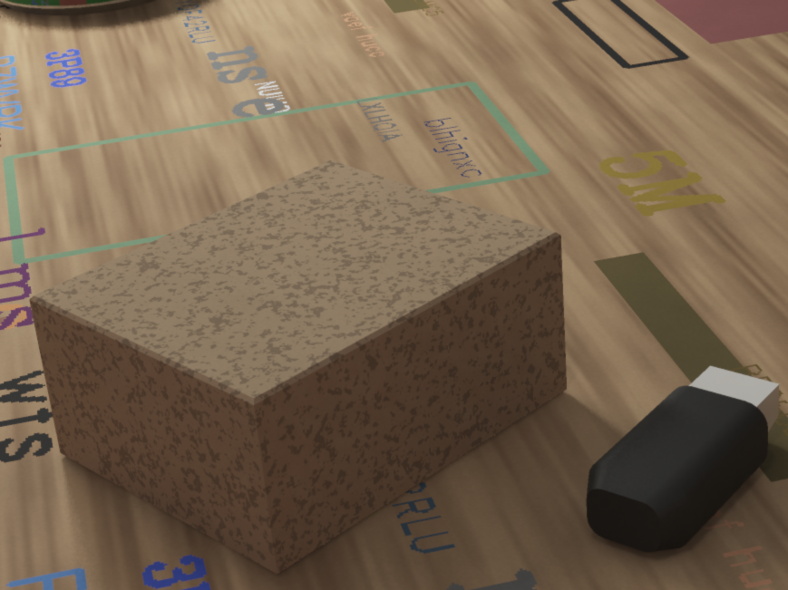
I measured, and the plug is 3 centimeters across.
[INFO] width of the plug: 3 centimeters
